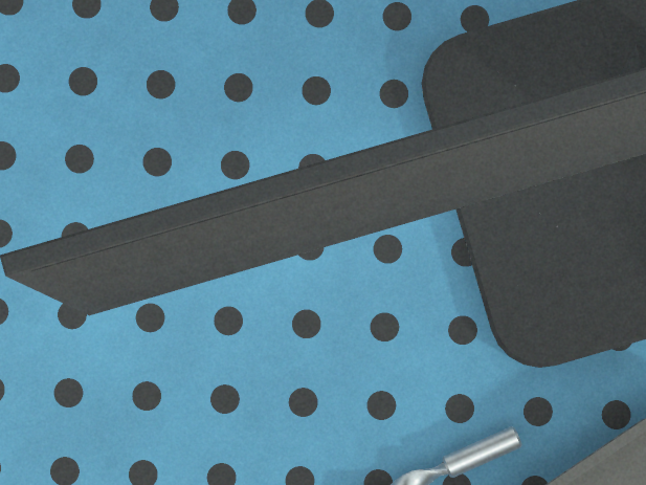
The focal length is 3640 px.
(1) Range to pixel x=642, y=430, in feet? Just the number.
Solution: 5.8
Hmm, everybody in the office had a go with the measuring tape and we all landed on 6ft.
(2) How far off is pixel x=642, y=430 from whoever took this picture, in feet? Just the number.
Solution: 6
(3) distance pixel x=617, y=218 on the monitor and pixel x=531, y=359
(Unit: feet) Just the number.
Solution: 0.3
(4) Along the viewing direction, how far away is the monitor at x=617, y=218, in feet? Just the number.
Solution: 6.1
